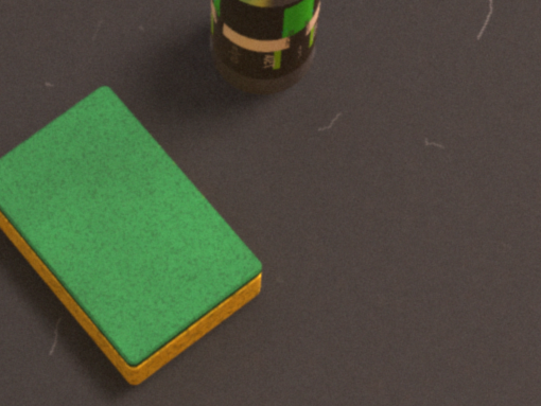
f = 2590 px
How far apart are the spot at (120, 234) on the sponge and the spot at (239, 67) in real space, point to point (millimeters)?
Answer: 92 mm.
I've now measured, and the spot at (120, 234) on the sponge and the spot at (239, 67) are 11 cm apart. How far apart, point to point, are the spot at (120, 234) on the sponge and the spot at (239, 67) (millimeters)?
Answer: 110 mm.
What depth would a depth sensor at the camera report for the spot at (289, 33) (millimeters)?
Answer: 1252 mm.
